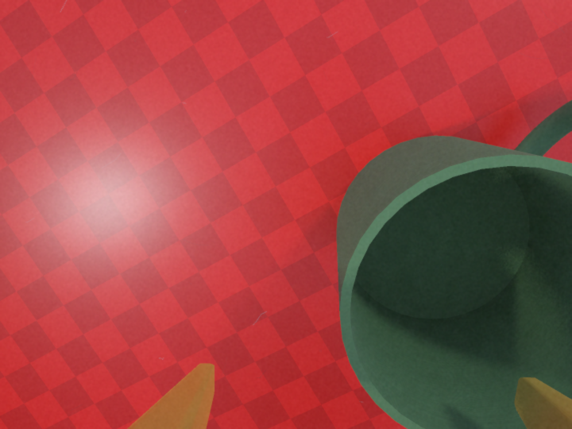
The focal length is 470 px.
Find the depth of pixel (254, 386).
250 mm

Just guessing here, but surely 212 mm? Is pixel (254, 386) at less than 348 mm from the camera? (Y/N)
Y

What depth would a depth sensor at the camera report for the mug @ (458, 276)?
223 mm

